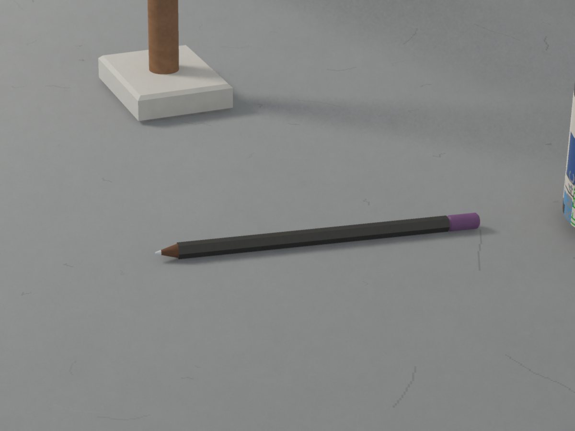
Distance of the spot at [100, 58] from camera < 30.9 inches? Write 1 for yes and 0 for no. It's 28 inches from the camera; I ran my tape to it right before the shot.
1

